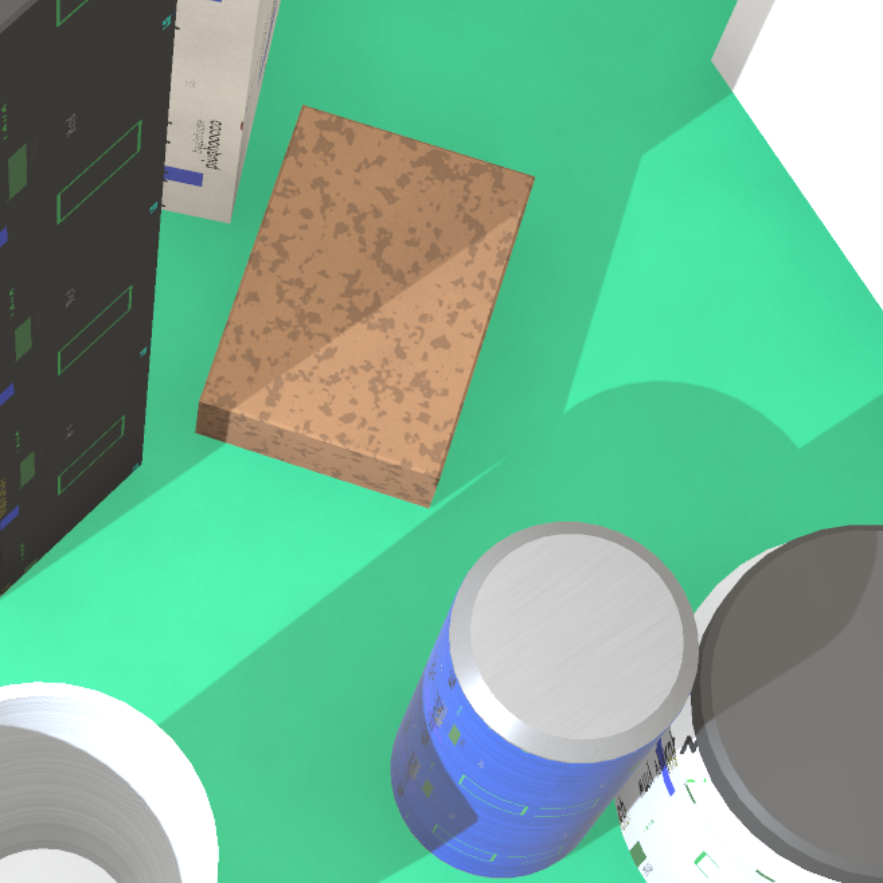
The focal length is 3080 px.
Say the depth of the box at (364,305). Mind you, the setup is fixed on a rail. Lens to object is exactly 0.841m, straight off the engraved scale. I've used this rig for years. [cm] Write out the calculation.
Distance from the camera ≈ 84.1 cm (given)
Answer: 84.1 cm
